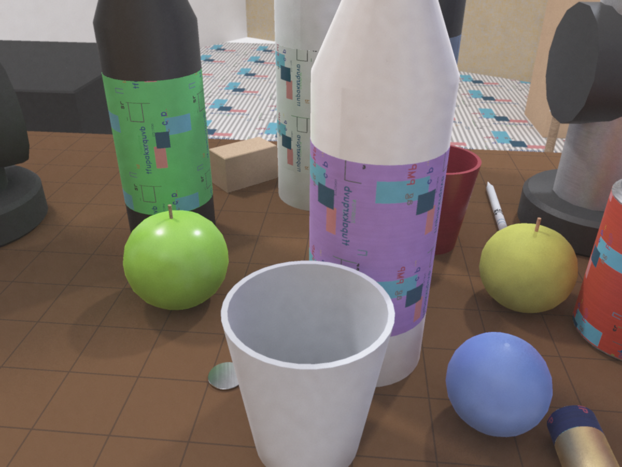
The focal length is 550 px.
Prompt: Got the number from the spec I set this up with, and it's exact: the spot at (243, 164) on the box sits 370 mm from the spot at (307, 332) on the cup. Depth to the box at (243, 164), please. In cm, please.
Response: 70.8 centimeters from the camera.

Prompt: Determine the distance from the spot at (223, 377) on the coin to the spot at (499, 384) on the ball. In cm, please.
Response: 20.3 centimeters

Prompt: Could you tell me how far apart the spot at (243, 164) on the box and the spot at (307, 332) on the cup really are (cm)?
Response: 37 centimeters

